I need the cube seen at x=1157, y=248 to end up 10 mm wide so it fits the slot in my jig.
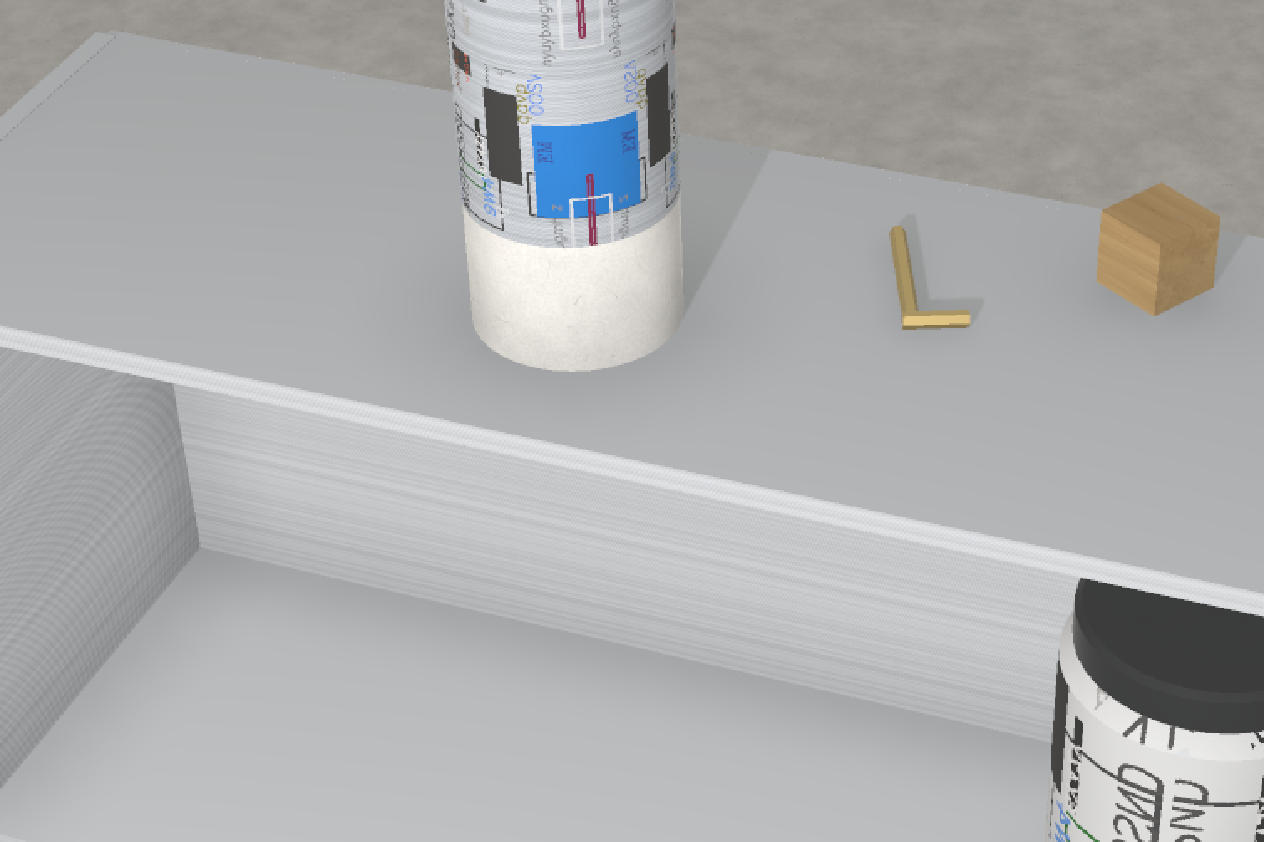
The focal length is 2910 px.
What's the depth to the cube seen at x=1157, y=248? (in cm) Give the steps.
Physical size ≈ 3.3 cm
Endpoints: (1099, 243), (1216, 255)
Size in the image = √((1216 − 1099)² + (255 − 243)²) = 118 px
Depth = focal length × physical size / size in the image = 2910 × 3.3 / 118 = 81.4 cm
